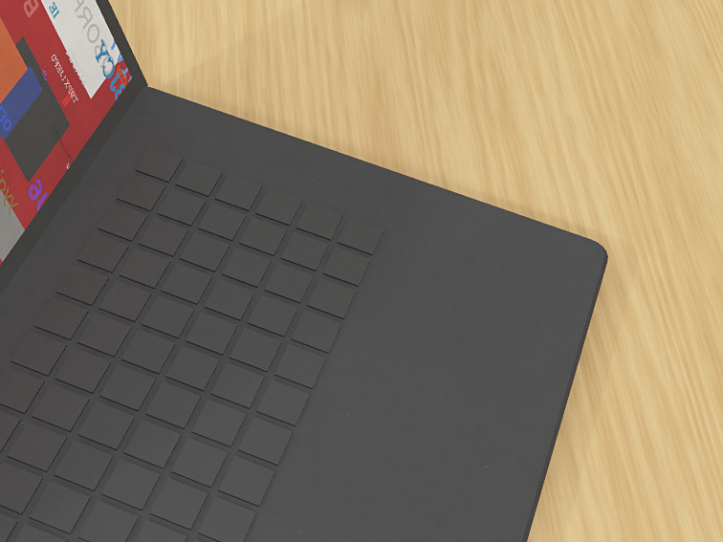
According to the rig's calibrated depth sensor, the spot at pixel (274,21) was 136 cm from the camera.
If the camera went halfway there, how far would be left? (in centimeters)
68cm
